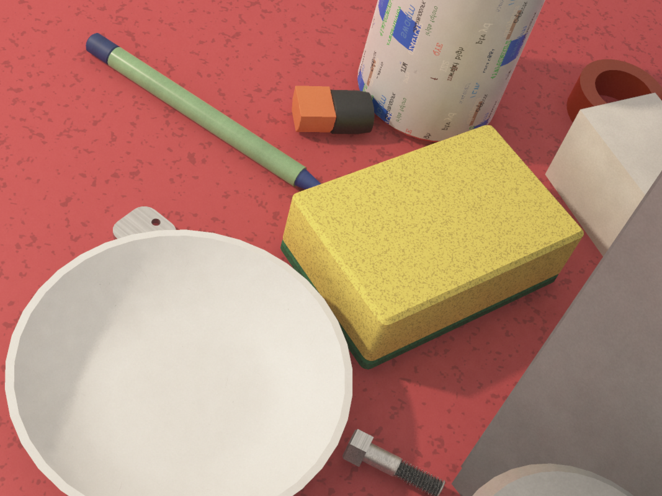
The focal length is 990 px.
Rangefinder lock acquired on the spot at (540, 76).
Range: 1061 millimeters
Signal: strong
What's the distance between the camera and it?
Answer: 1061 millimeters.
